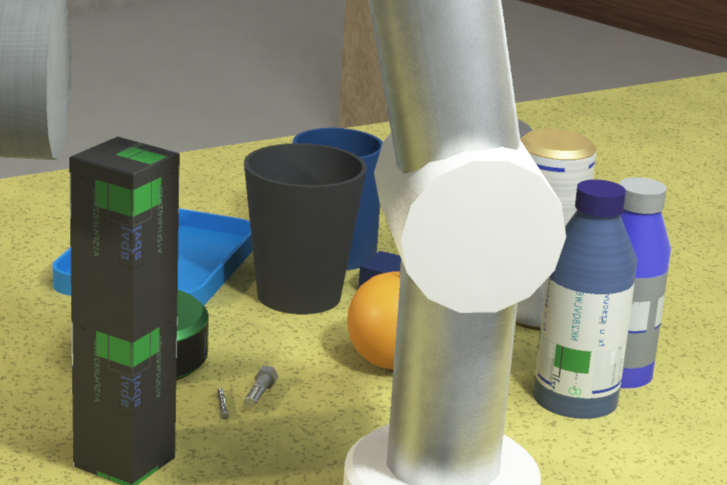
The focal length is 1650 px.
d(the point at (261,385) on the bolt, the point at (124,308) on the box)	16.7 centimetres
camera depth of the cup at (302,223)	112 centimetres
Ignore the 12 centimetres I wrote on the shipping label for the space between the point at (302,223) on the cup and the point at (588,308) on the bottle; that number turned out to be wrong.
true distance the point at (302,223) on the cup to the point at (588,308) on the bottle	21.6 centimetres
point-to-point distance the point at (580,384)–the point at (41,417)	33.2 centimetres
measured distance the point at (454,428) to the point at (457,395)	2 centimetres
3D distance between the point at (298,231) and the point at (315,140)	14.6 centimetres
